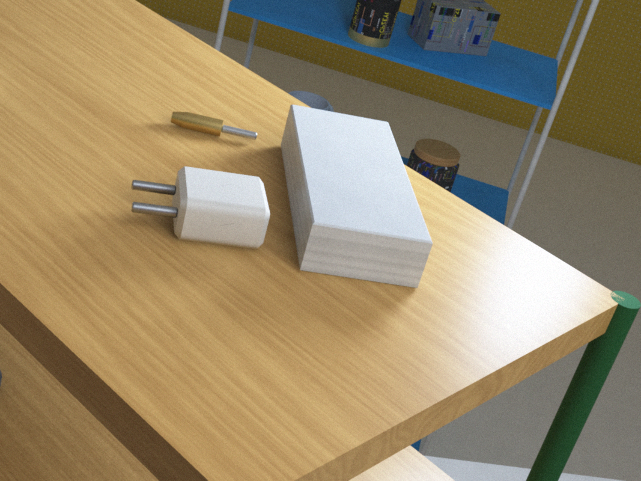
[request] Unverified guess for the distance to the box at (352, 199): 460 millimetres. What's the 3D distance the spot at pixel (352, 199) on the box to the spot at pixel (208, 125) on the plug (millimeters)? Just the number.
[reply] 108
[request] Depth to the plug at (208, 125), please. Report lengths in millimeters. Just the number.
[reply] 521
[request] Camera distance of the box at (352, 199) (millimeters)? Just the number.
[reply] 449
